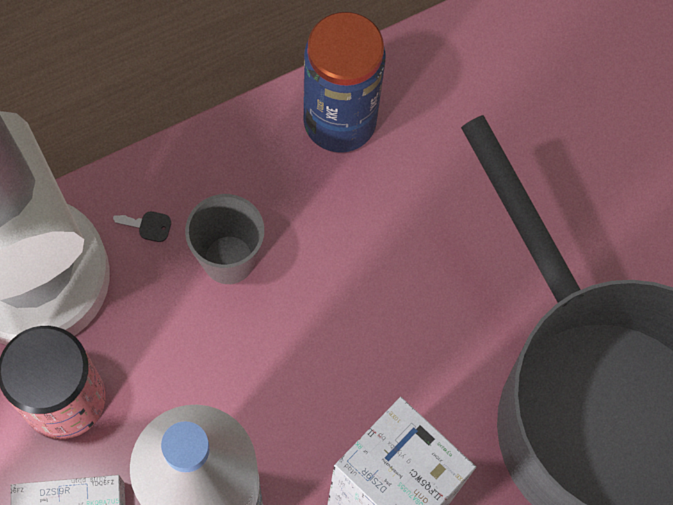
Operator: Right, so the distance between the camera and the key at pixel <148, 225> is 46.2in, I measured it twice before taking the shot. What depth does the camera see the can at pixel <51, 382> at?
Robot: 40.1in
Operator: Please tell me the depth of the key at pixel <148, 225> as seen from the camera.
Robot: 46.2in
